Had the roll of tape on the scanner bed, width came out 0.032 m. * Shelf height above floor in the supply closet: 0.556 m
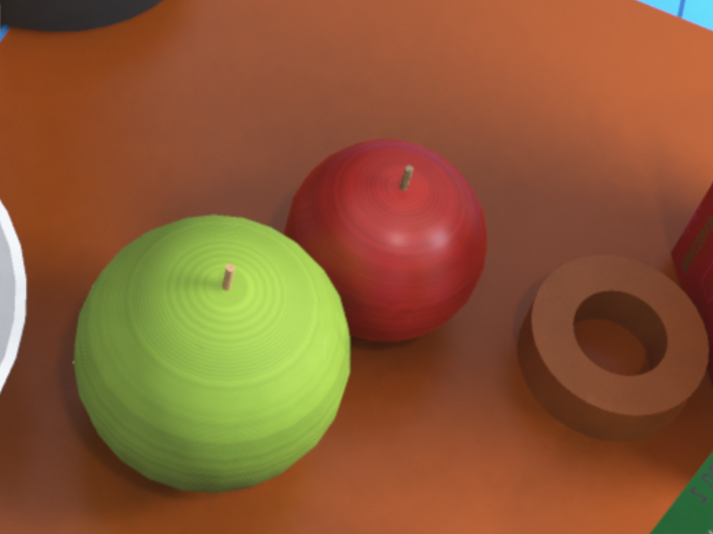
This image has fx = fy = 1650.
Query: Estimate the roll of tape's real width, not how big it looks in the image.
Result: 0.032 m
